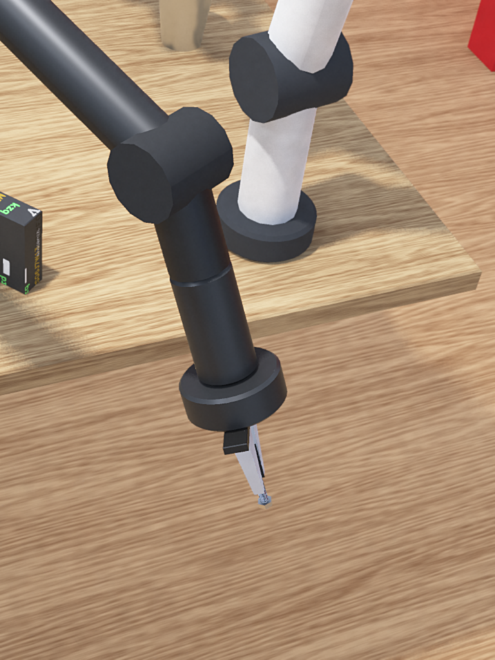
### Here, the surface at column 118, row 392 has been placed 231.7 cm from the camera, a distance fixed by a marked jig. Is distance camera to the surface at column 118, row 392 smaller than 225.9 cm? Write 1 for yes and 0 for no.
0

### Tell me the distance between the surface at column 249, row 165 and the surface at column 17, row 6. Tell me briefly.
Straight line: 50 cm.

